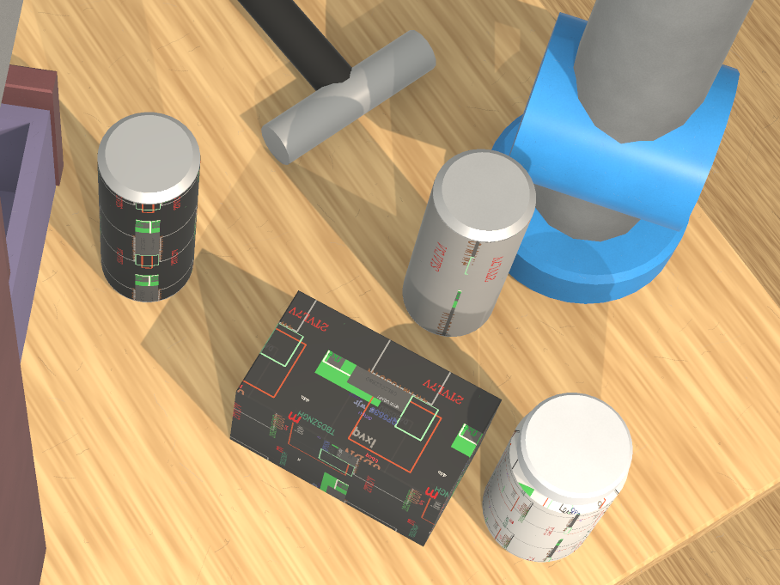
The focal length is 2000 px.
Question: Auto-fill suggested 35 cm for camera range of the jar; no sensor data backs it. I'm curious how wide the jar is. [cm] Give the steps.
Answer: Depth ~ 100.5 cm
Edges: (504, 450), (610, 505)
Apparent size = sqrt((610 - 504)**2 + (505 - 450)**2) = 119 px
Actual size = depth * apparent size / focal length = 100.5 * 119 / 2000 = 6.0 cm
